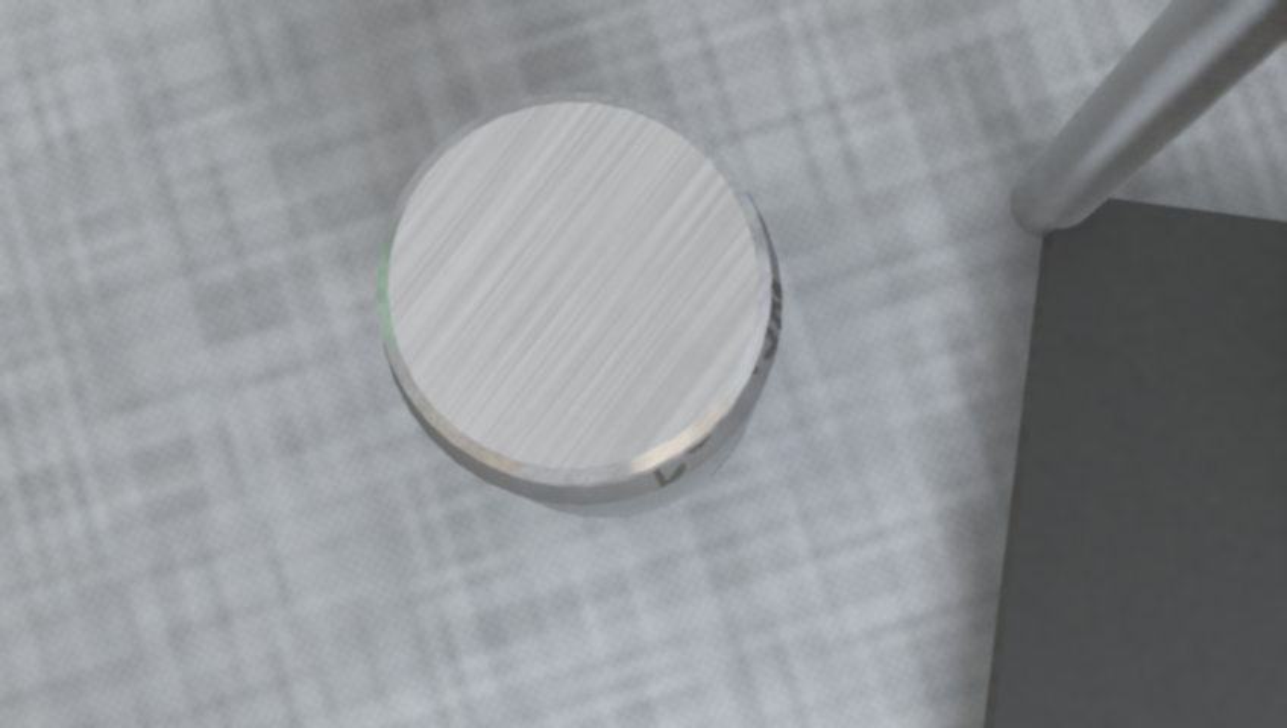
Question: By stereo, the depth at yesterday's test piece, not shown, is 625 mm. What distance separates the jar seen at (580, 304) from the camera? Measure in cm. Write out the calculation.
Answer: Physical size ≈ 6.0 cm
Endpoints: (389, 223), (768, 375)
Size in the image = sqrt((768 - 389)^2 + (375 - 223)^2) = 408 px
Focal length ≈ 1870 px
Distance = focal length * physical size / size in the image = 1870 * 6.0 / 408 = 27.5 cm
